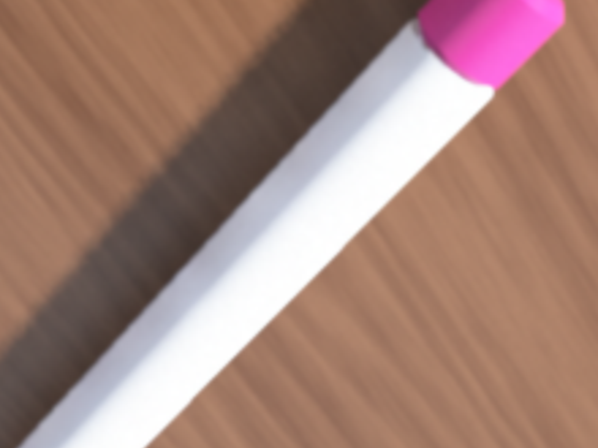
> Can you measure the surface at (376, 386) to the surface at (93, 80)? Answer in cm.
4.8 cm.
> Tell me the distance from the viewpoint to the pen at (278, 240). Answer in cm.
12.6 cm.
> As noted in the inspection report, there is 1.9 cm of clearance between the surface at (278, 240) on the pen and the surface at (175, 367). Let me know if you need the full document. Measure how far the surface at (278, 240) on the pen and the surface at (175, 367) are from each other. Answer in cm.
1.9 cm.
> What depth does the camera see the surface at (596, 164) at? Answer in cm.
13.4 cm.
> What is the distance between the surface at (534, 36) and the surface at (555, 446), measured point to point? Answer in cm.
5.8 cm.
